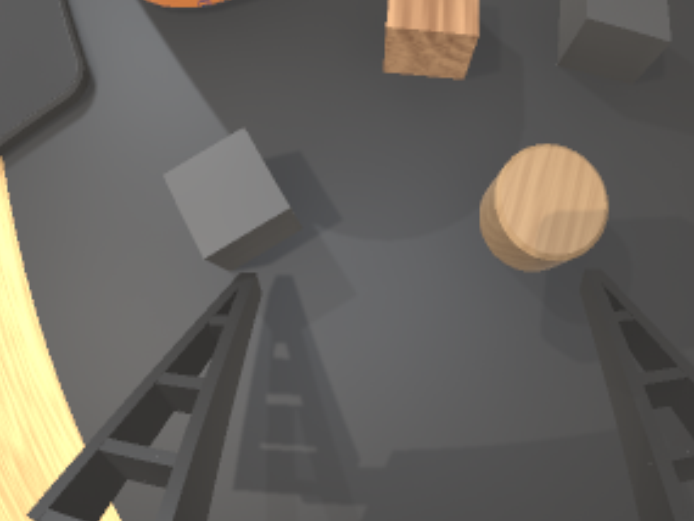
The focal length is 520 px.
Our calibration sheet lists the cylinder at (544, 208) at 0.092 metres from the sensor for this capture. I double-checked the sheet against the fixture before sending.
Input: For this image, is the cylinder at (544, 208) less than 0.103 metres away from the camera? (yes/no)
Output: Yes.
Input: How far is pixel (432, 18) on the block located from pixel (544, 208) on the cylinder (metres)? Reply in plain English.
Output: Straight line: 0.045 metres.
